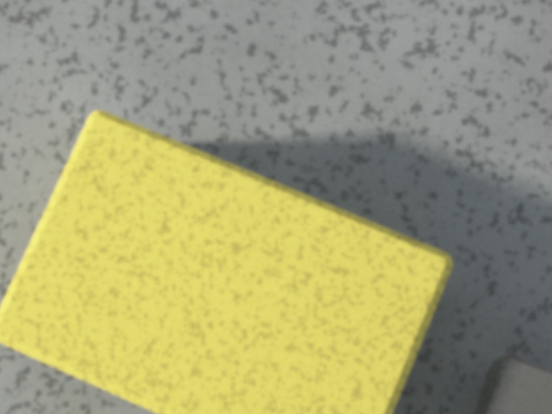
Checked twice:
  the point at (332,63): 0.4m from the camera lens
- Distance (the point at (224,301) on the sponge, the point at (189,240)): 0.019m
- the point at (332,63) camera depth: 0.4m
